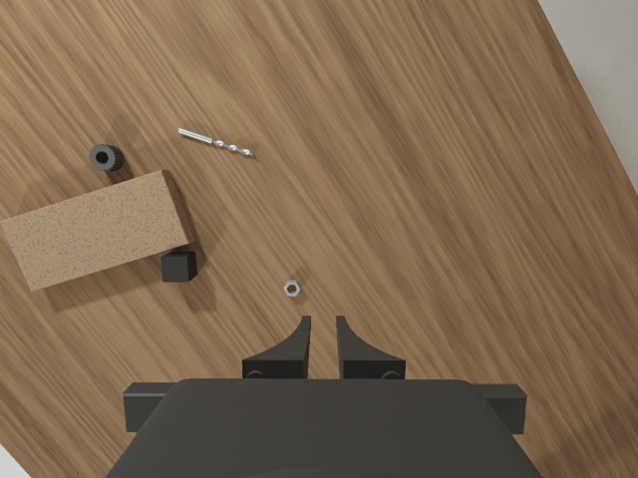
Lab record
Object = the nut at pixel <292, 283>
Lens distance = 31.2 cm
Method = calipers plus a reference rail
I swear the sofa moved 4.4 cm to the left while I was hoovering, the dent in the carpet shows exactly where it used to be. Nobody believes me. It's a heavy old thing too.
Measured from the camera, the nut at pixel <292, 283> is 31.2 cm away.
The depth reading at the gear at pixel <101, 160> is 29.4 cm.
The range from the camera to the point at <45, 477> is 35.2 cm.
